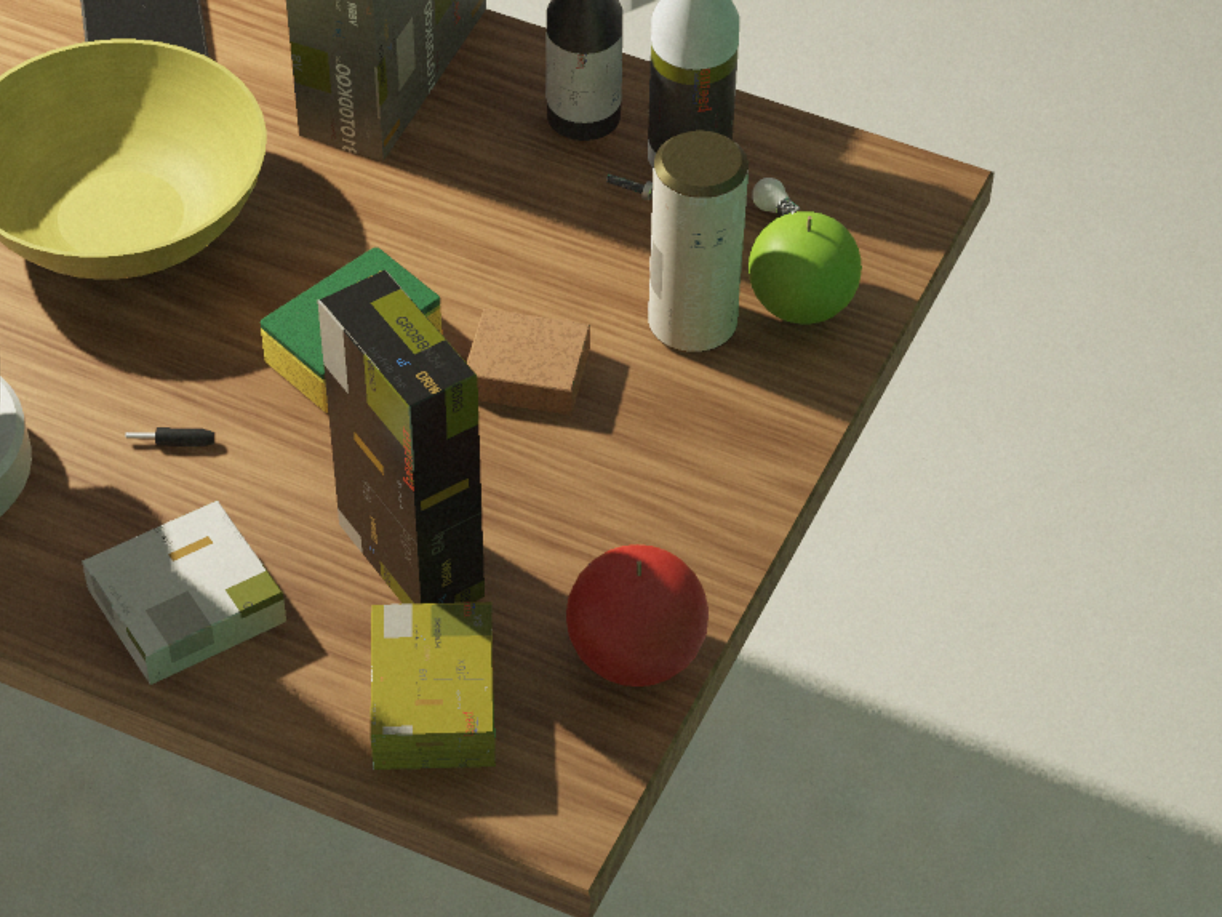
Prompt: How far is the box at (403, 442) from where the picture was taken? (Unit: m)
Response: 1.46 m.

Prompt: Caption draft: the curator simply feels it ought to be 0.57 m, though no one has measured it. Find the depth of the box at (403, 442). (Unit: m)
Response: 1.46 m.

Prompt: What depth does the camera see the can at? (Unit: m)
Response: 1.62 m.

